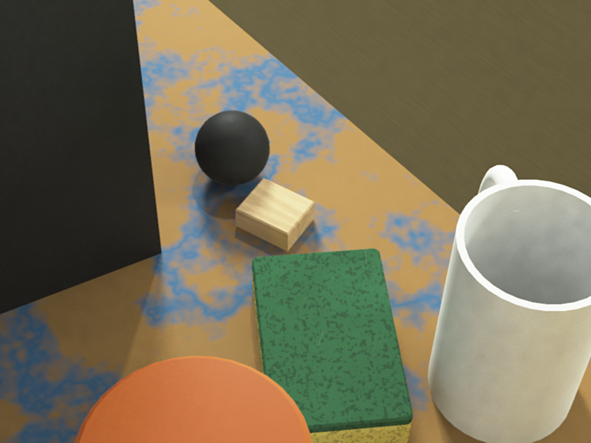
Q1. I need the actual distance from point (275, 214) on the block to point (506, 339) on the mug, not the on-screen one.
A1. ~0.165 metres

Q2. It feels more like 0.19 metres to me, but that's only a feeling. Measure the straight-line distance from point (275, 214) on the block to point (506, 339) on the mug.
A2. ~0.165 metres

